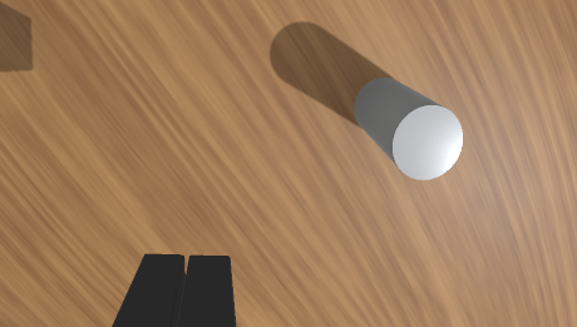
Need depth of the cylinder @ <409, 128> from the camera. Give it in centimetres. 15.9
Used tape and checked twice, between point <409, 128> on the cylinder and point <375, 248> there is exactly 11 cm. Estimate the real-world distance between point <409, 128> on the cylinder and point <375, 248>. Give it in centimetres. 11
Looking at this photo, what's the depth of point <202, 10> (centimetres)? 20.4
